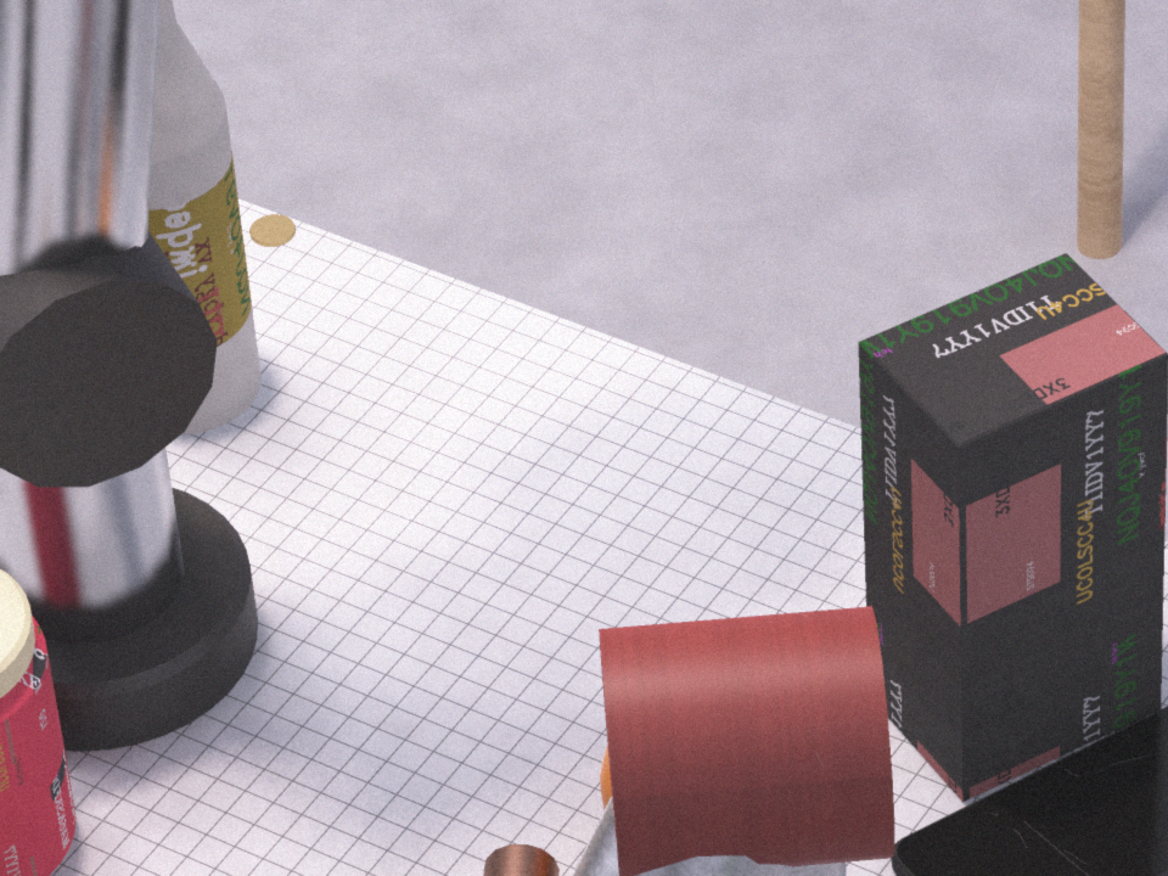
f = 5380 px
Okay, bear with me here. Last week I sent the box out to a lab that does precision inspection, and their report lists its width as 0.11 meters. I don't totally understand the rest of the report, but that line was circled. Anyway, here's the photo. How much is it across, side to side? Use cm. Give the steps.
True size: about 11.0 cm (your figure)
There's nothing to calculate: the width is 11.0 cm.
